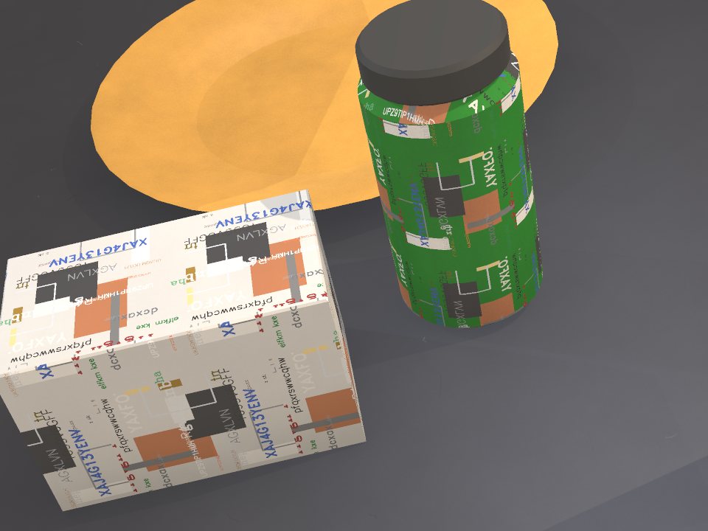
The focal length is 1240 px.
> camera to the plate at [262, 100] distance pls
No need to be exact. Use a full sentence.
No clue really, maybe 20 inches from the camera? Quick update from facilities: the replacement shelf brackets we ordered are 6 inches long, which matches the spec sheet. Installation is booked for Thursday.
The plate at [262, 100] has a depth from the camera of 27 inches.
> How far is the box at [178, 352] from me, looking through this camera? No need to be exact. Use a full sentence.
Along the camera's viewing axis, the box at [178, 352] is 17 inches out.
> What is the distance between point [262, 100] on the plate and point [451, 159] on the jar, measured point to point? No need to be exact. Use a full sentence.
In the real scene, point [262, 100] on the plate and point [451, 159] on the jar are separated by 10 inches, point to point.
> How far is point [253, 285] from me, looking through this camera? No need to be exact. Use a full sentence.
Seen from the camera, point [253, 285] lies at a depth of 18 inches.
